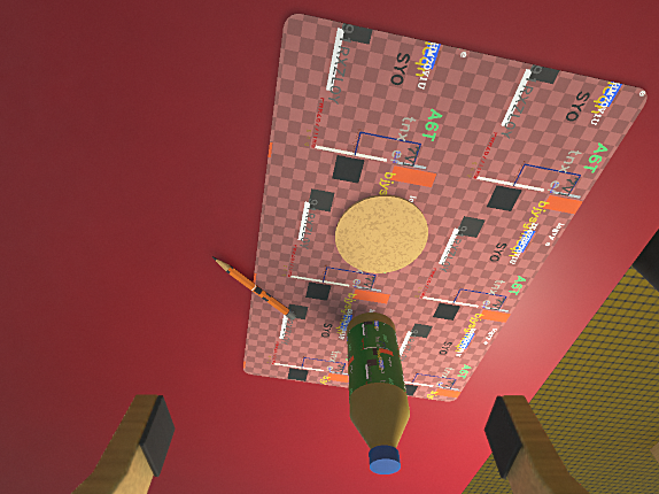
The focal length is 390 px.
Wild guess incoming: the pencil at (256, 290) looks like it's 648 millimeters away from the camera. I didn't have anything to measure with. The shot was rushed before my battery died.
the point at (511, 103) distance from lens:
356 millimeters
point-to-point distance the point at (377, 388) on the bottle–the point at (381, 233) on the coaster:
165 millimeters
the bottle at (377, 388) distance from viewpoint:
418 millimeters
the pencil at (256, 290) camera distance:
477 millimeters
